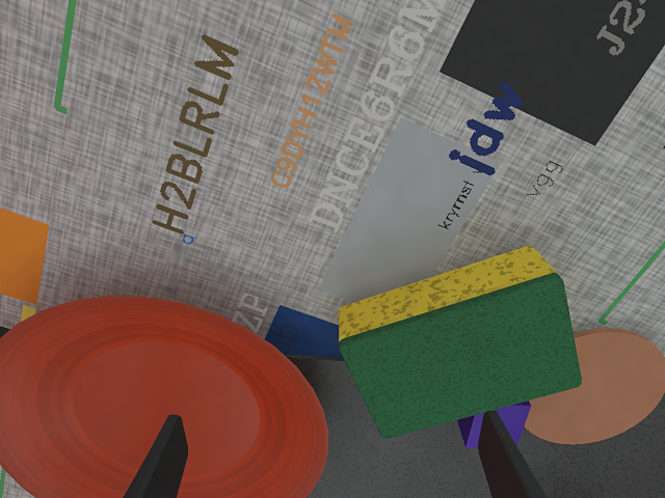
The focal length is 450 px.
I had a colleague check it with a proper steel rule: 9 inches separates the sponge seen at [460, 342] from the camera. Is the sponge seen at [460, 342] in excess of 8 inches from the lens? yep
